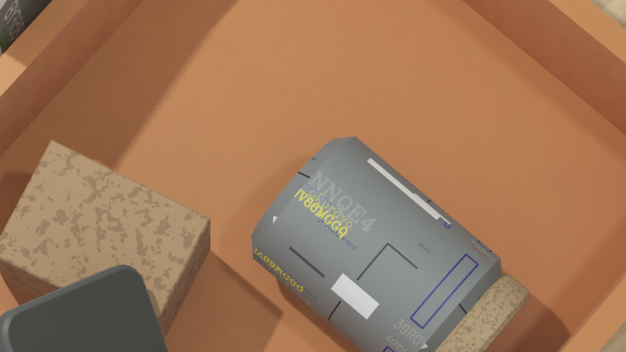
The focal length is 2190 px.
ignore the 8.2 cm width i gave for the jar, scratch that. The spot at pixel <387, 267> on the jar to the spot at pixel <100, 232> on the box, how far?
around 11.7 cm
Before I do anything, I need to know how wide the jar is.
around 6.6 cm
